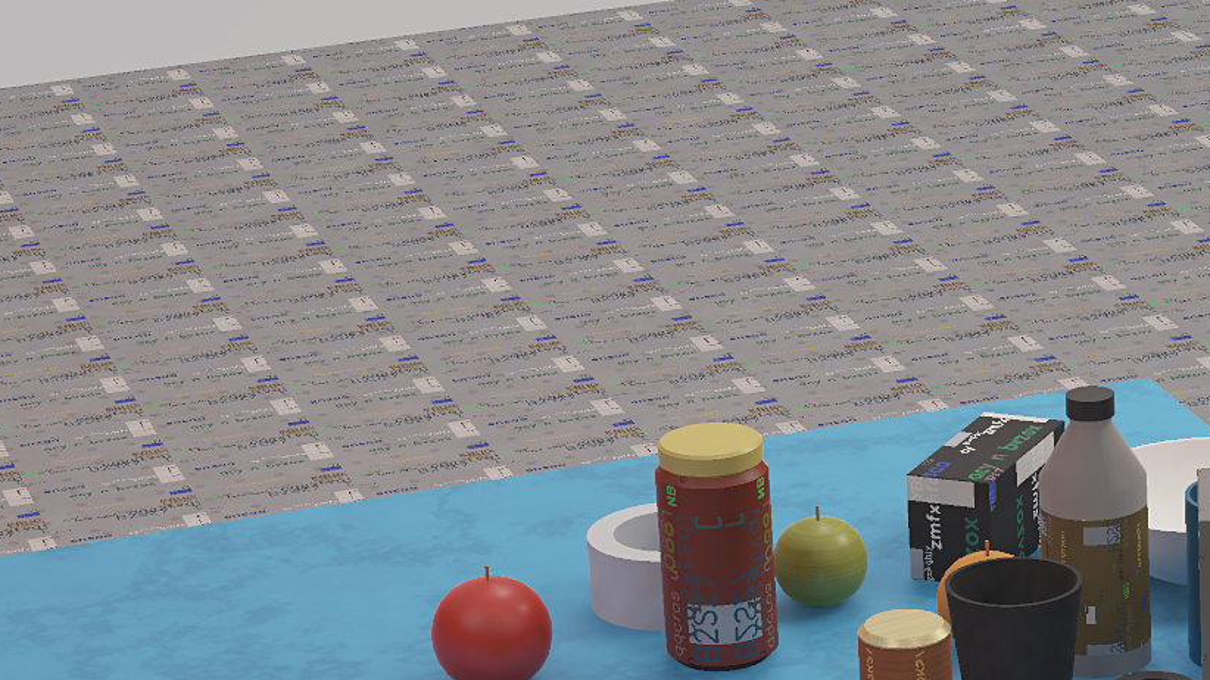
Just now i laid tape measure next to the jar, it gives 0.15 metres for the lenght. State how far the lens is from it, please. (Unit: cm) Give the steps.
Actual size ≈ 15.0 cm (your figure)
Edges: (708, 422), (723, 669)
Size in the image = √((723 - 708)² + (669 - 422)²) = 247 px
Focal length ≈ 4900 px
Distance from the camera = focal length · actual size / size in the image = 4900 · 15.0 / 247 = 297.6 cm
